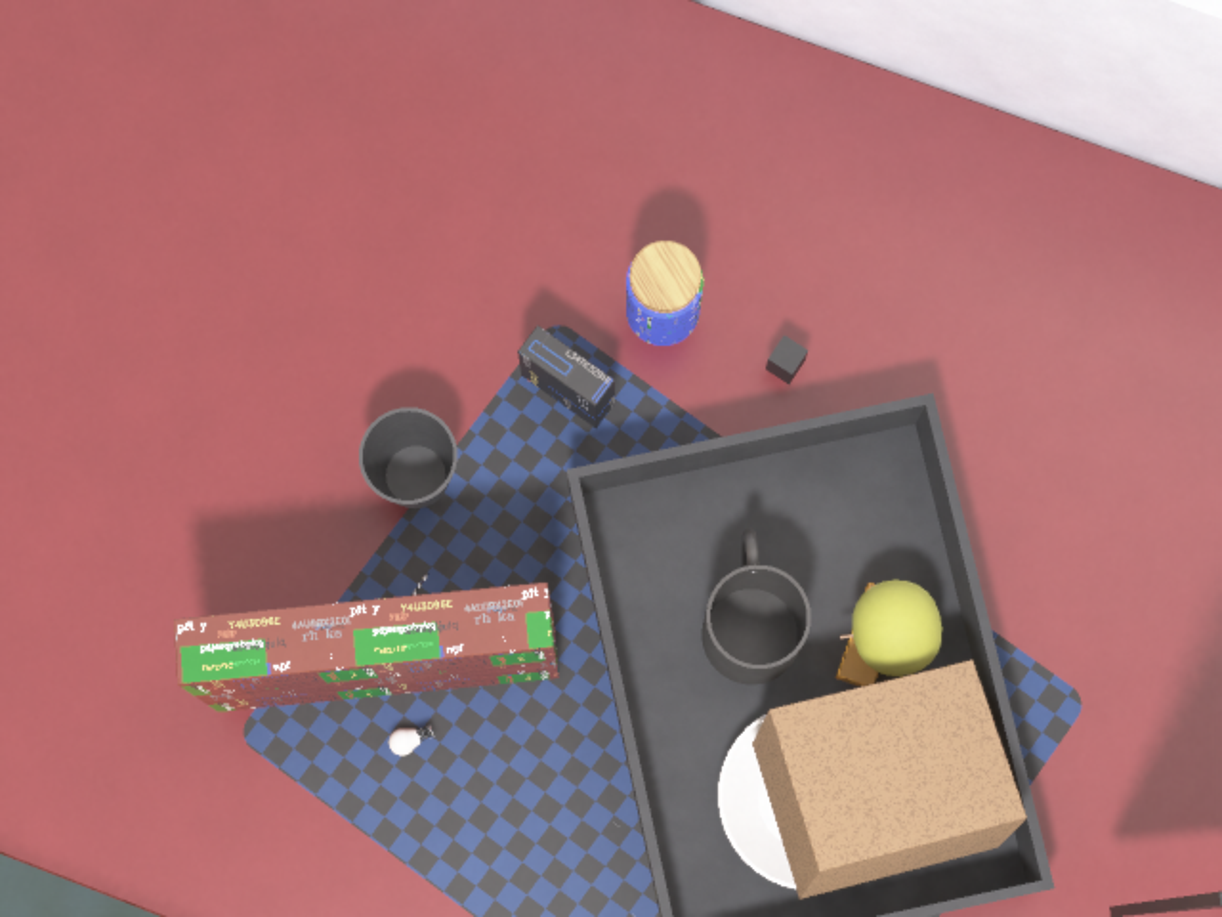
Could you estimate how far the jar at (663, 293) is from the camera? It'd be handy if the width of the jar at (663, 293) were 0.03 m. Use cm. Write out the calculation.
True size ≈ 5.9 cm
Opposite edges: (627, 293), (701, 293)
Size in the image = 701 - 627 = 74 px
Focal length ≈ 2500 px
Depth = focal length × true size / size in the image = 2500 × 5.9 / 74 = 199.3 cm
